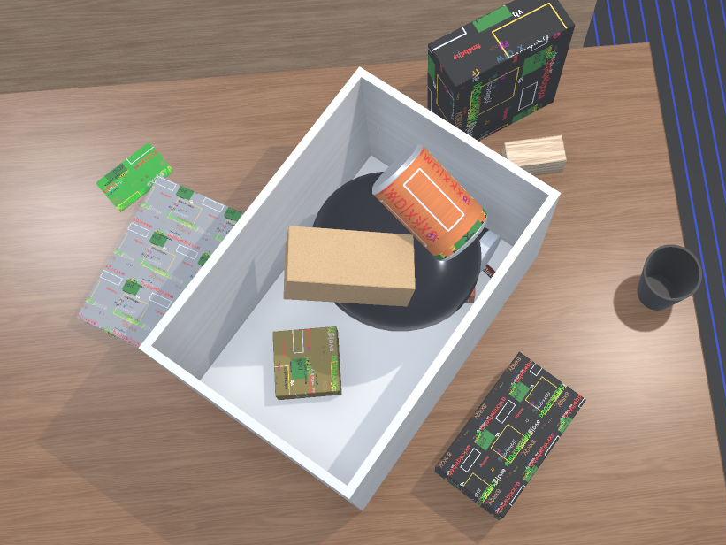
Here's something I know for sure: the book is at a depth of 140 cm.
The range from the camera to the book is 140 cm.
